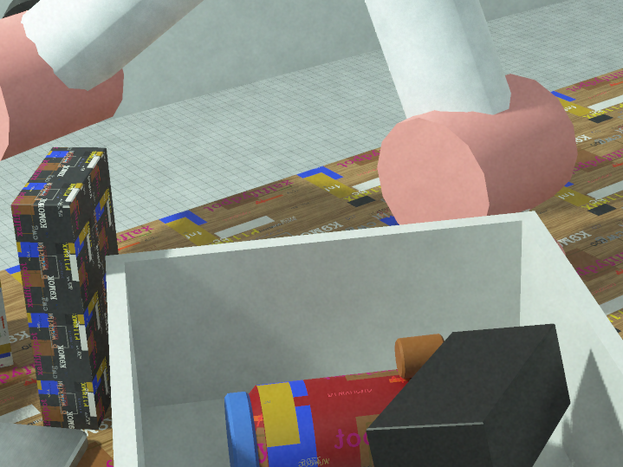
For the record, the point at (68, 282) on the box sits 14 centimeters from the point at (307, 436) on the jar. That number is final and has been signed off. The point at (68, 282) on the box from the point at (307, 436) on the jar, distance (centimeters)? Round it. 14 centimeters.
